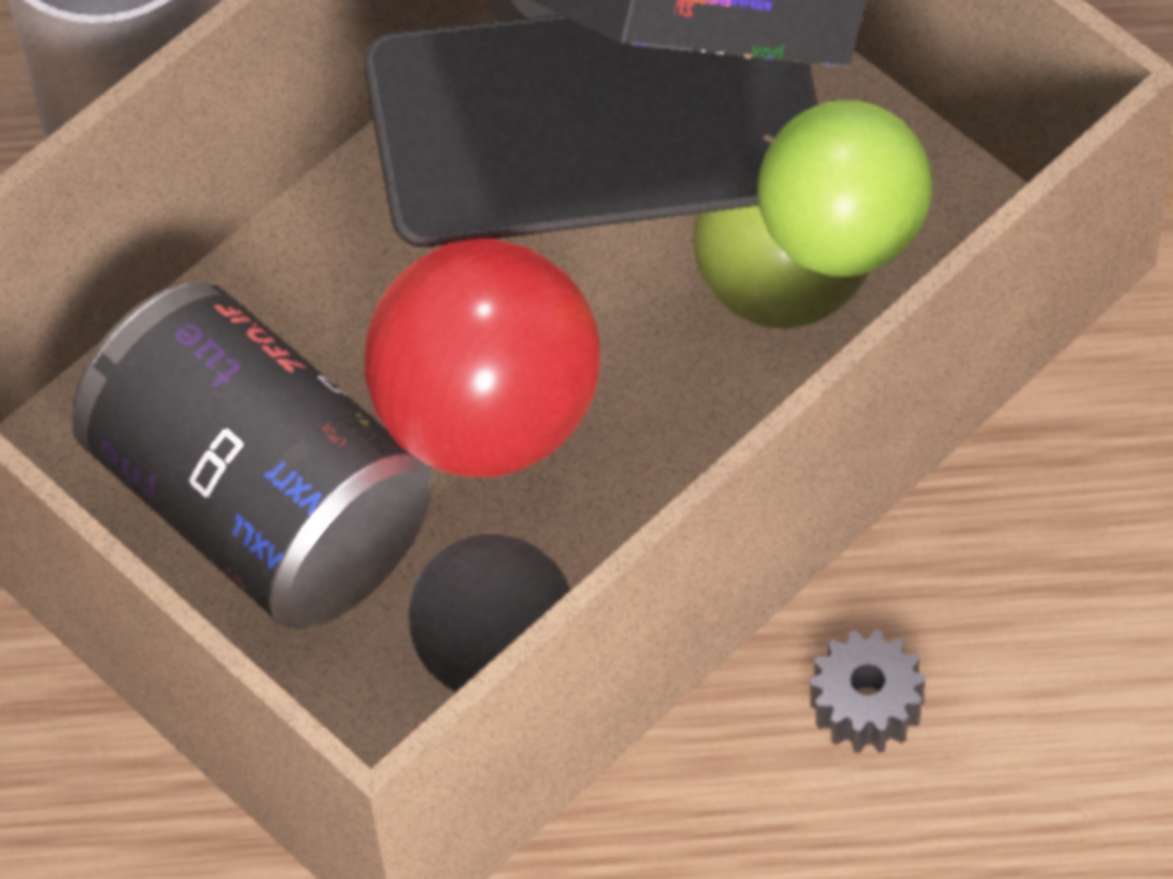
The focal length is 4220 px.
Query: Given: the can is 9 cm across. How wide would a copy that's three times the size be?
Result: 27 cm
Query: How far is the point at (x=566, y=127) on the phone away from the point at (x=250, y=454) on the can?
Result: around 19 cm
